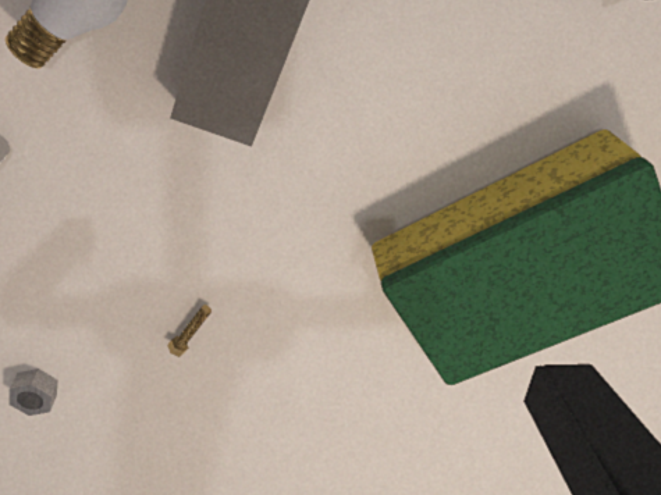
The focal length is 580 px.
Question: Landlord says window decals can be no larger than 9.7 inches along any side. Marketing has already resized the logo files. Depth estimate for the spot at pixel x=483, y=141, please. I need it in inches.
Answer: 8.4

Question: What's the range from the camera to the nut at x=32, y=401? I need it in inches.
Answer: 10.3

